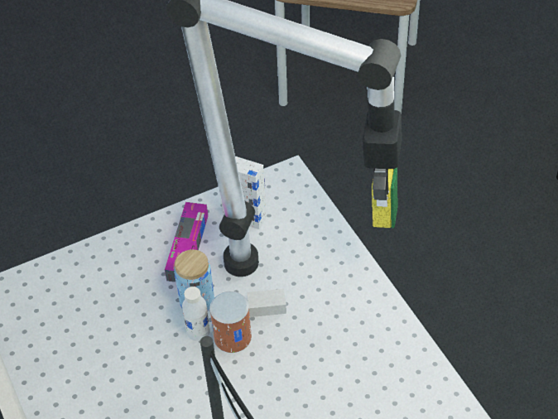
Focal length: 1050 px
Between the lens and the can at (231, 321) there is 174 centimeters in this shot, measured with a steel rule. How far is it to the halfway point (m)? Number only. 0.87
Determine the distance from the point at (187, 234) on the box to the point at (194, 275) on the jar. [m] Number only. 0.18
